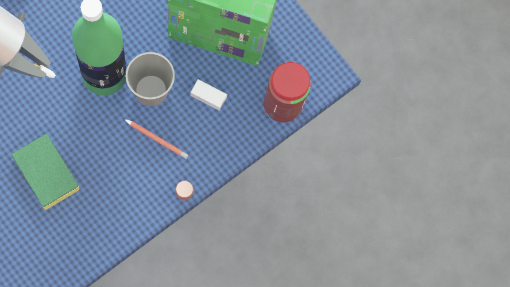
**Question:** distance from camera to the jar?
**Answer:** About 171 cm

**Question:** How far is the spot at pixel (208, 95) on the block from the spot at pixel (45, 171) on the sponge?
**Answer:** About 30 cm

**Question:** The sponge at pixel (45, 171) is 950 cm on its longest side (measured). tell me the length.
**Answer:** 950 cm can't be right. It looks like about 11 cm.

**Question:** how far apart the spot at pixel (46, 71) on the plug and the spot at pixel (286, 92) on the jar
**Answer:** About 38 cm

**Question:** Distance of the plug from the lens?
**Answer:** About 158 cm

